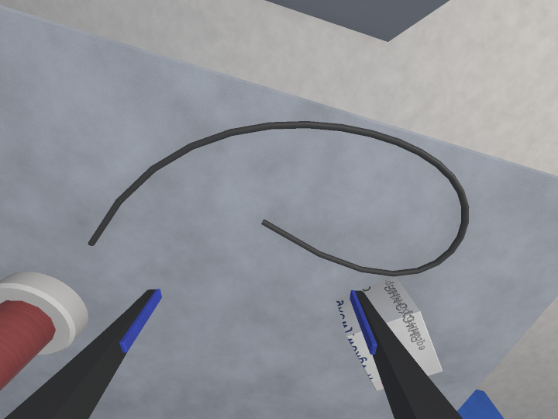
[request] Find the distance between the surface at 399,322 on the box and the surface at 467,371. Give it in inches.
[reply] 6.9 in
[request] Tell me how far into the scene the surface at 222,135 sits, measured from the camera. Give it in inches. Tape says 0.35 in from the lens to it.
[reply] About 7.2 in, going by the photo. Is 0.35 in a typo?
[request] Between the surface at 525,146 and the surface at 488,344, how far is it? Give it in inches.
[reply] 48.3 in
